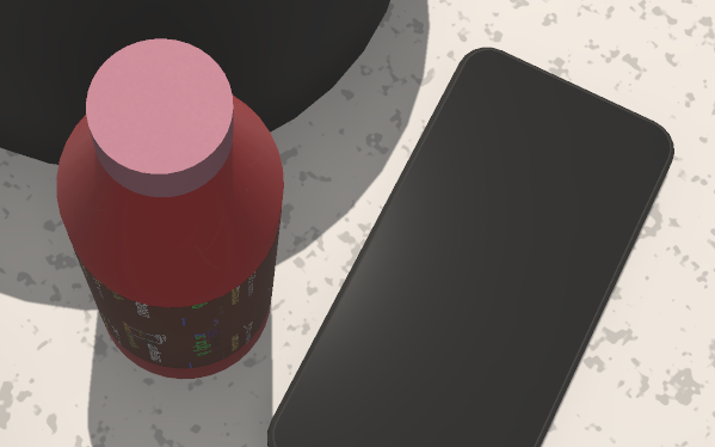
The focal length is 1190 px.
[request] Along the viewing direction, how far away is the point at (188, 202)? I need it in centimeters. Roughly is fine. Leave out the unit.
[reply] 25
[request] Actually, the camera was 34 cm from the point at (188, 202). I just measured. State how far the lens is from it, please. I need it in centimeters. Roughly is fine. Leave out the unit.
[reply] 34
